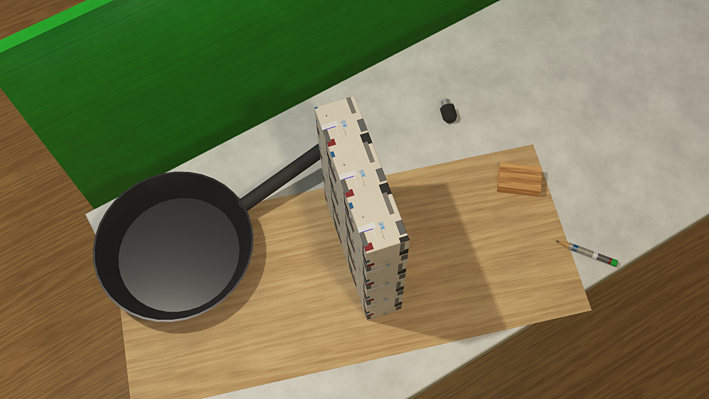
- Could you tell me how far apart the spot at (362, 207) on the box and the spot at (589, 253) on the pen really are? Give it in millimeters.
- 442 mm
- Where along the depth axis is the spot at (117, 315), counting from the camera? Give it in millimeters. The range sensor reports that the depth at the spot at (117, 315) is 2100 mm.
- 2100 mm
